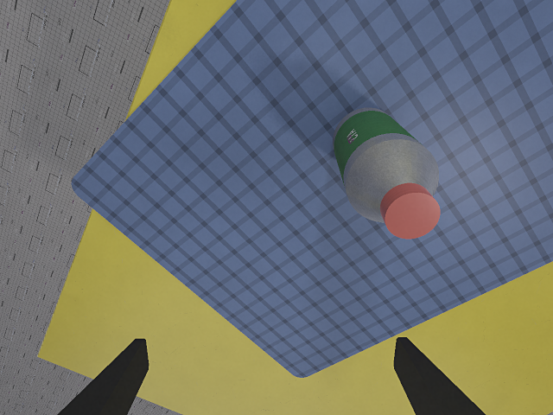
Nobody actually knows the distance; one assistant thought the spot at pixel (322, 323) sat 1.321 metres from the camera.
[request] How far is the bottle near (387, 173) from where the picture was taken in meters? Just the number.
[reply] 0.199
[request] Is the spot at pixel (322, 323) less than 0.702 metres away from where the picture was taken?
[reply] Yes.
